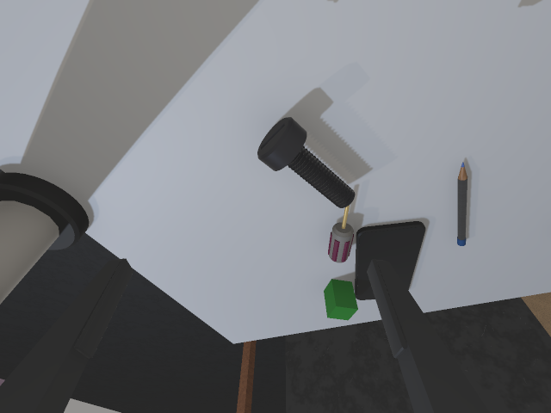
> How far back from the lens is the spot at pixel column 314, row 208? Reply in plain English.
The spot at pixel column 314, row 208 sits about 25.8 centimeters away.
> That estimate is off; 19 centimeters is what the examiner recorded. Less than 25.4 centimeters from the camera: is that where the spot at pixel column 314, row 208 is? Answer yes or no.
yes
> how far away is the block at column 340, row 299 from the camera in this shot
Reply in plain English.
It's 23.4 centimeters away.
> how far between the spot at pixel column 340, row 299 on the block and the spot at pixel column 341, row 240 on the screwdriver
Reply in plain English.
It comes to 7.6 centimeters.
